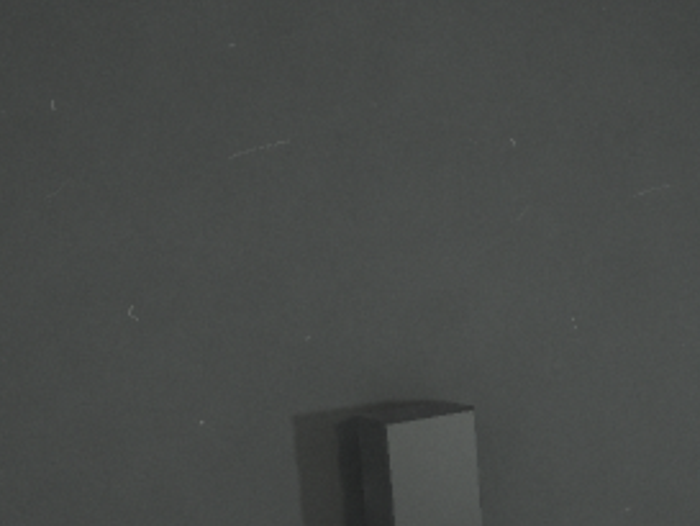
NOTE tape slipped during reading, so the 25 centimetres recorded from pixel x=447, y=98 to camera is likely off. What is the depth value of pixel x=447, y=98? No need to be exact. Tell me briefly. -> Depth: 34 centimetres.
